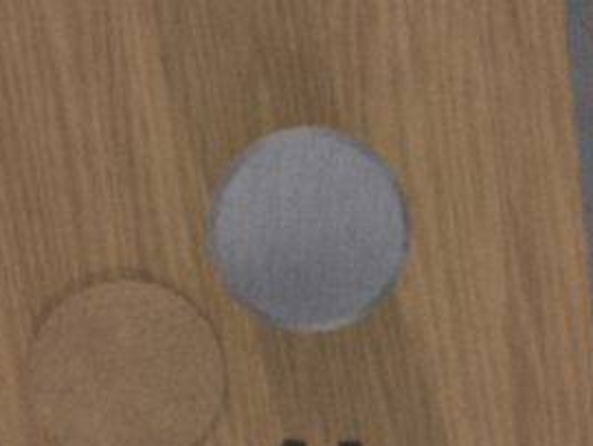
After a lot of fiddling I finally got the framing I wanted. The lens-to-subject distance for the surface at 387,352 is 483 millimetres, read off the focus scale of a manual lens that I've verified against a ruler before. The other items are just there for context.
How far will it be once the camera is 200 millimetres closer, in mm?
283 millimetres
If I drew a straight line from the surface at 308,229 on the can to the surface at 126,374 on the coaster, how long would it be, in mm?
212 millimetres
